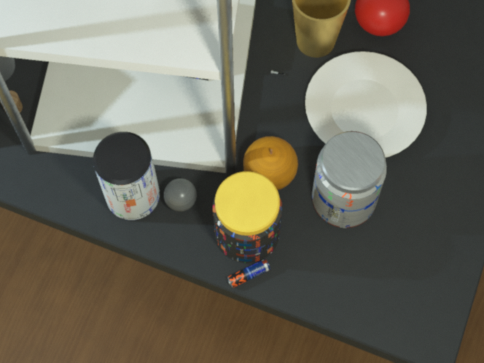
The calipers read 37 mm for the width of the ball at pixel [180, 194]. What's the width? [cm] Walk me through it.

True size = 3.7 cm (given)
There's nothing to calculate: the width is 3.7 cm.
